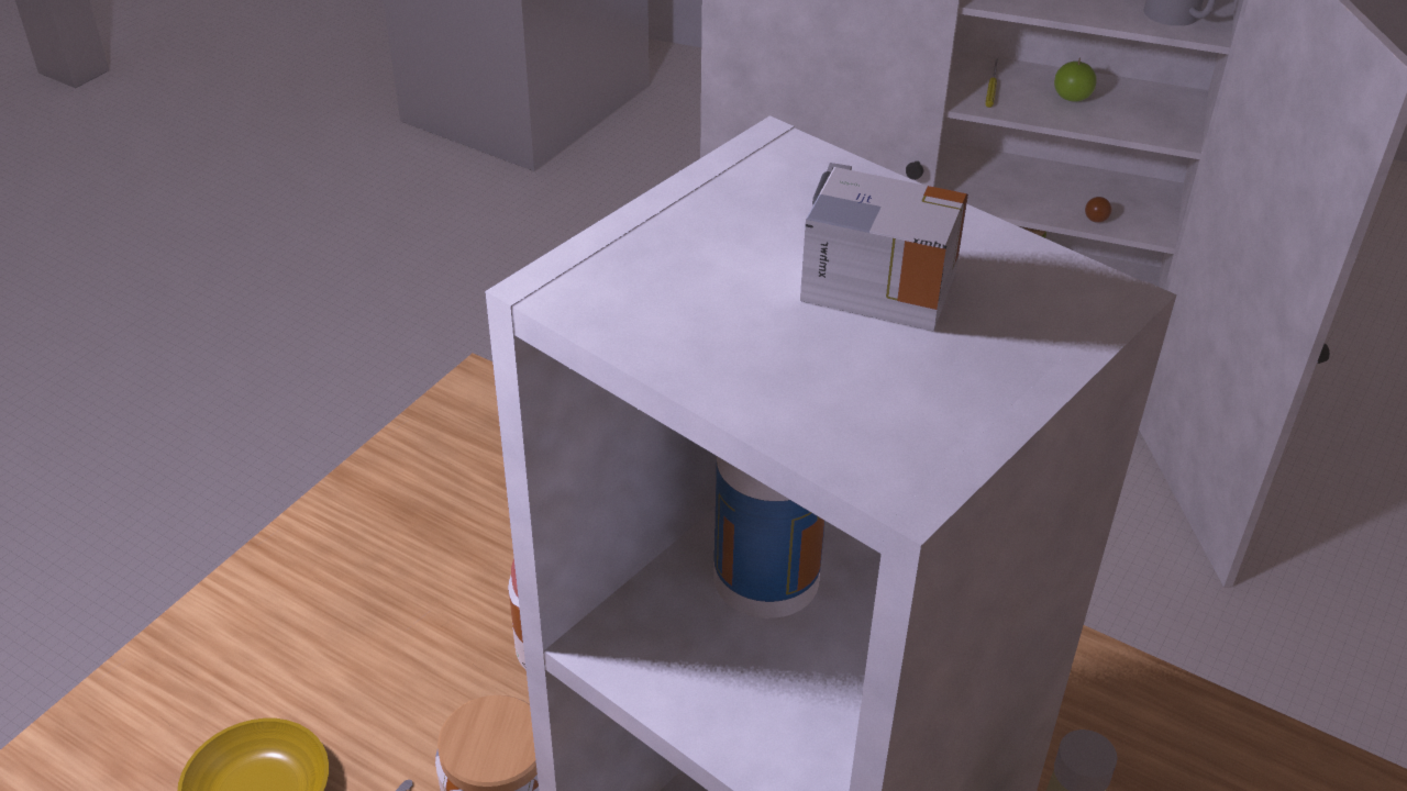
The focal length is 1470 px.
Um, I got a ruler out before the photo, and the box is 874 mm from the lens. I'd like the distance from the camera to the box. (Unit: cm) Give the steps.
Depth = 87.4 cm (as stated)
No estimate is needed, so the answer is 87.4 cm.
